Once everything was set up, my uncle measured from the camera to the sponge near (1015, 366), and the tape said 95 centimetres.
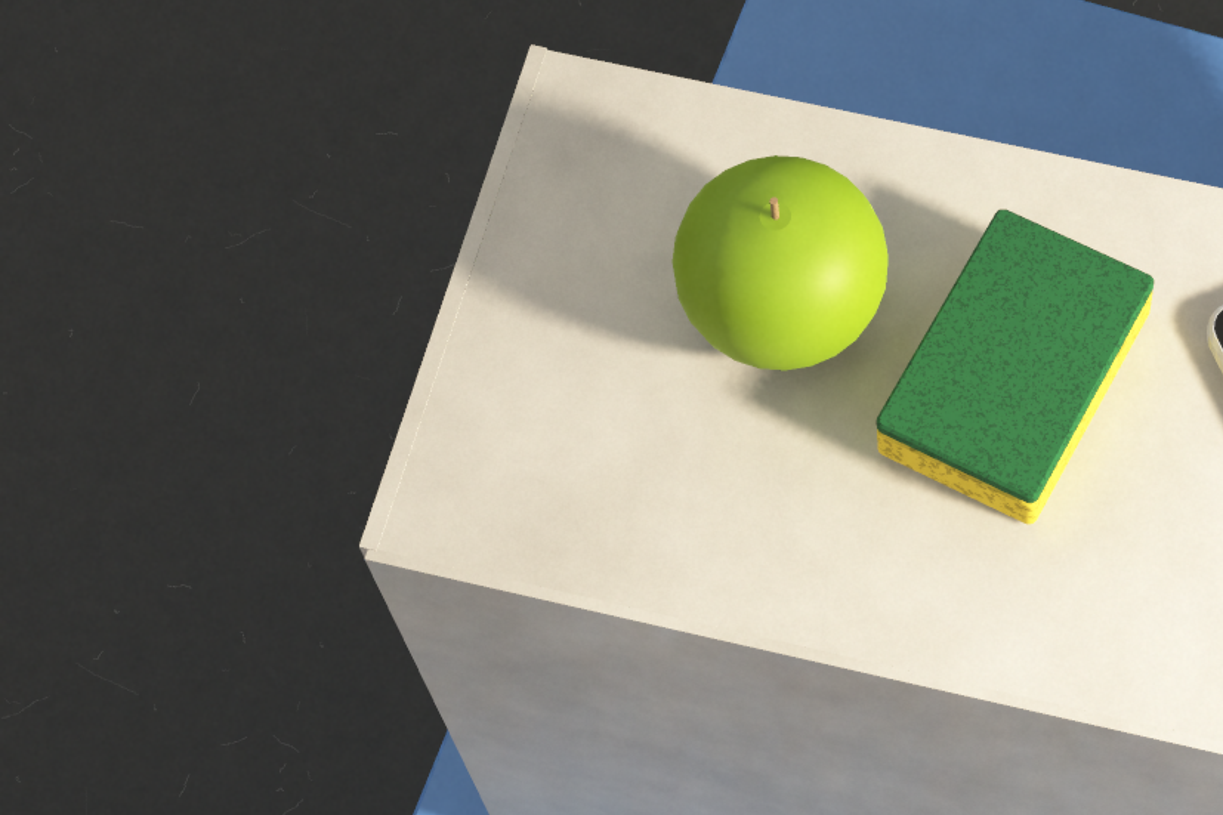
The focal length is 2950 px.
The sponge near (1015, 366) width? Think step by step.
Distance from the camera ≈ 95.0 cm (your figure)
Edge pixels: (934, 320), (1096, 408)
Size in pixels = sqrt((1096 - 934)^2 + (408 - 320)^2) = 184 px
True size = distance from the camera * size in pixels / focal length = 95.0 * 184 / 2950 = 5.9 cm
